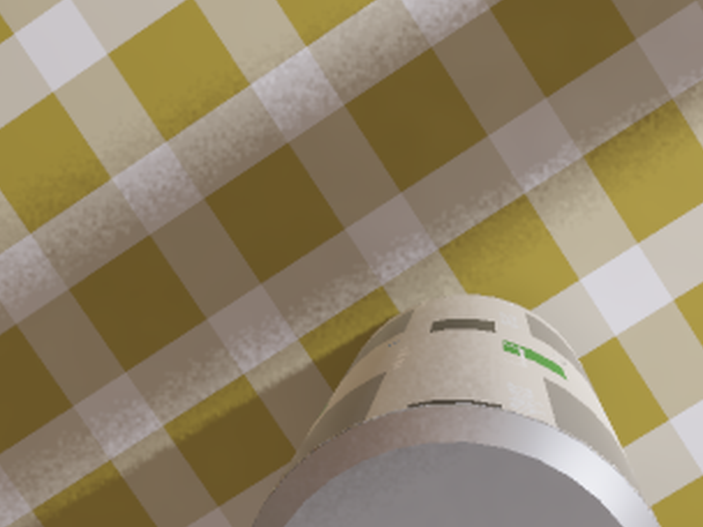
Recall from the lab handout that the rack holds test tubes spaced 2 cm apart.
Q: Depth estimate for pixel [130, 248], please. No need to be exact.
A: The z-distance from the camera to pixel [130, 248] is 26 cm.
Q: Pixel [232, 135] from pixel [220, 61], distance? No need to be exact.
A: The straight-line distance between pixel [232, 135] and pixel [220, 61] is 2 cm.
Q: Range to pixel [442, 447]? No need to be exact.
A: Measured from the camera, pixel [442, 447] is 13 cm away.
